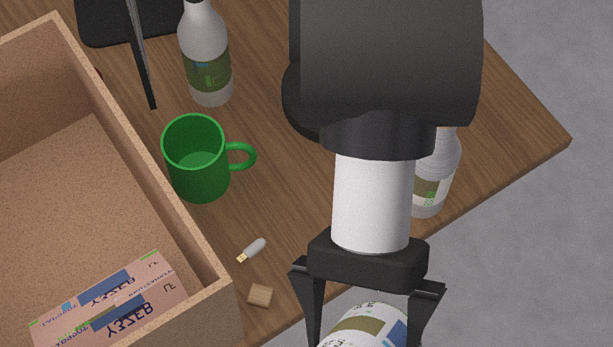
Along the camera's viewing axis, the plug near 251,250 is 110.8 cm out.
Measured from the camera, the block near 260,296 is 107.9 cm away.
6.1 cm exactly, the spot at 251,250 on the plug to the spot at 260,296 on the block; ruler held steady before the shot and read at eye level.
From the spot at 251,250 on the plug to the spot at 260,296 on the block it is 6.1 cm.
